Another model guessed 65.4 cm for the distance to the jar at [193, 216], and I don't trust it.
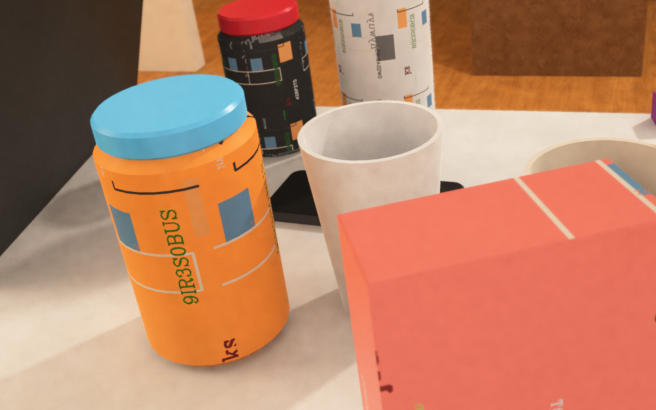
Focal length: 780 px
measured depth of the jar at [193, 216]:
39.1 cm.
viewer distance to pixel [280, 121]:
65.2 cm.
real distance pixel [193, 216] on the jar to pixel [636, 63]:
247.7 cm.
